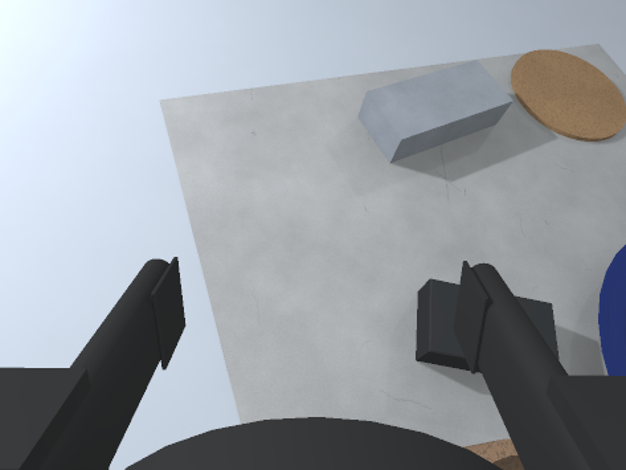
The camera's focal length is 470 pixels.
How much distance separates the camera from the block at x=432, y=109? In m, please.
0.318 m.
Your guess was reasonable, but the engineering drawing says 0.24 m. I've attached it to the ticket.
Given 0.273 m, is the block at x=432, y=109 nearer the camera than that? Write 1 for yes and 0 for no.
1
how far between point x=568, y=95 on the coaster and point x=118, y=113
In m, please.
0.263 m.
